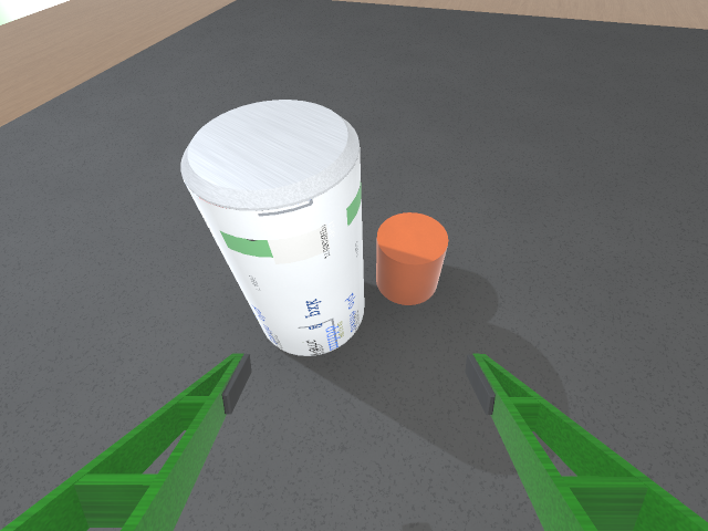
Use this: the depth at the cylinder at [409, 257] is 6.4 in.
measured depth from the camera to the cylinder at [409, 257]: 6.4 in
